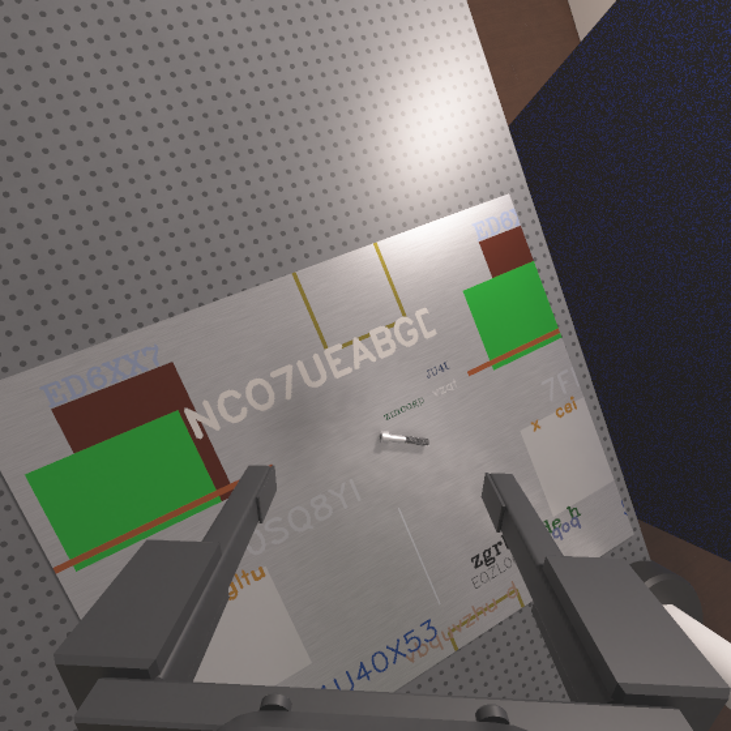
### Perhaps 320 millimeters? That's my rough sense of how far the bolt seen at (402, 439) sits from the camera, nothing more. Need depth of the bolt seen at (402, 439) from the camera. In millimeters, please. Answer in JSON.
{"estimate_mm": 244}

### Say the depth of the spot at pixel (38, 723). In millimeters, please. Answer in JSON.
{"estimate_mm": 207}

